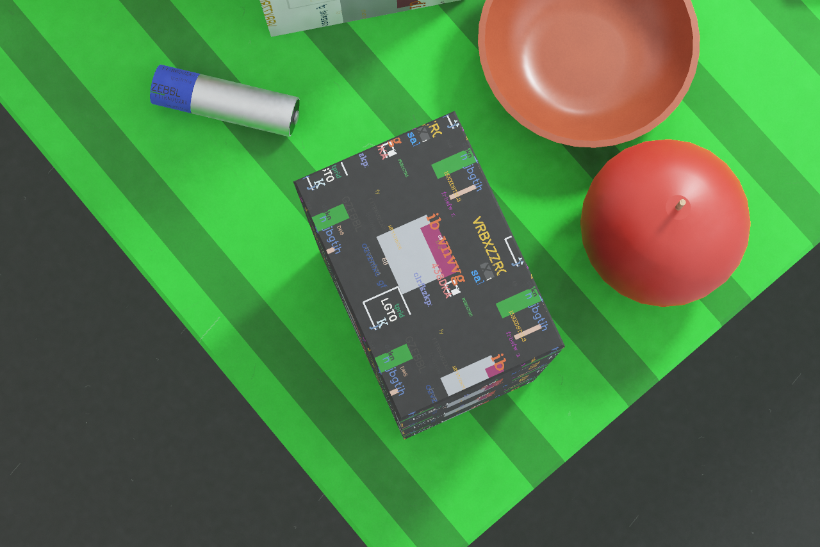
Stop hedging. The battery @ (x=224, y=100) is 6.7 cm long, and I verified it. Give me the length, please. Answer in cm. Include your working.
Real size ~ 6.7 cm, as given
So the length is 6.7 cm.
